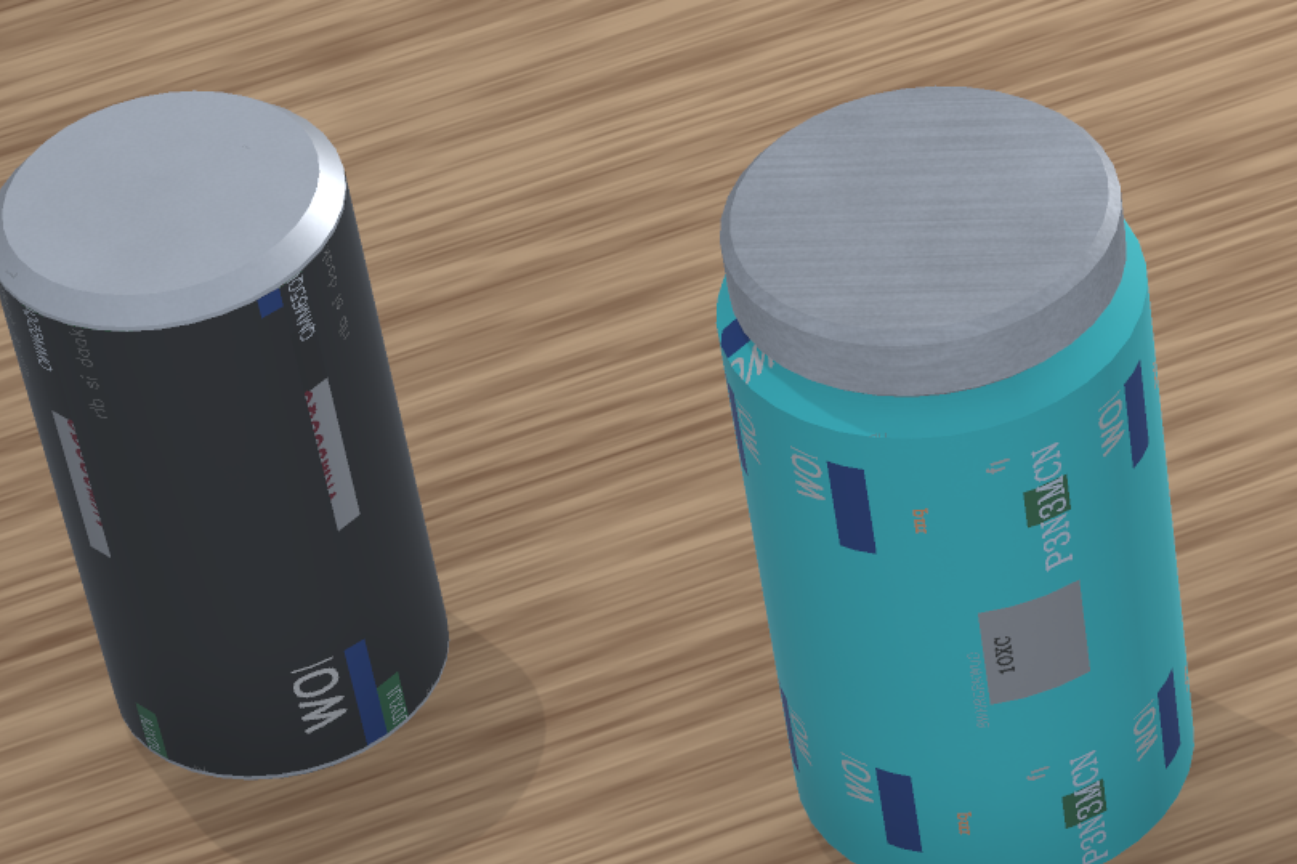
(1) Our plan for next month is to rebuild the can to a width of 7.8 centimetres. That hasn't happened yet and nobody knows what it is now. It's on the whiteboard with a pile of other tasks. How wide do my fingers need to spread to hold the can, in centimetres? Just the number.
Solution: 6.5
